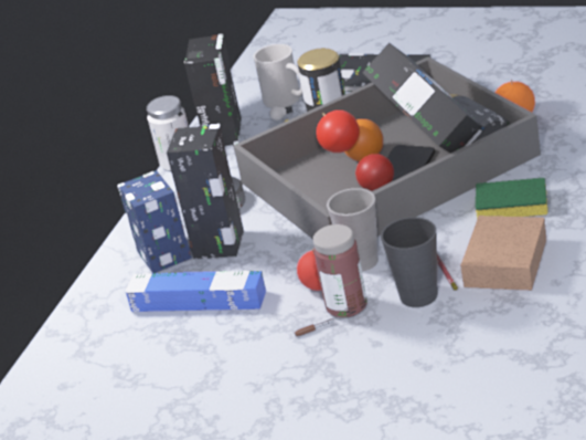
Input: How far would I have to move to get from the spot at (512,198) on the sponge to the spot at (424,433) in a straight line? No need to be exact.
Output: 0.5 metres
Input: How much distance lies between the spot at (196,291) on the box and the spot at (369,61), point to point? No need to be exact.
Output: 0.7 metres
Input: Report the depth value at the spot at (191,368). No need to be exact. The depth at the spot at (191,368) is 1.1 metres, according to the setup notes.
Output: 1.1 metres
